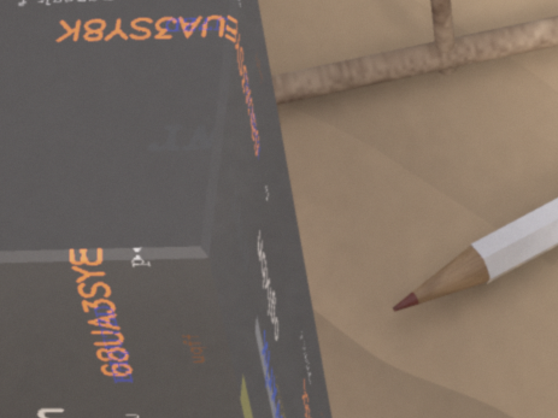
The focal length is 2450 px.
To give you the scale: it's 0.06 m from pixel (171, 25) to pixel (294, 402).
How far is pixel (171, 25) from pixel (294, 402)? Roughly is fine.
0.06 m.

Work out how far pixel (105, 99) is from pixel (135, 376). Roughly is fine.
0.03 m.

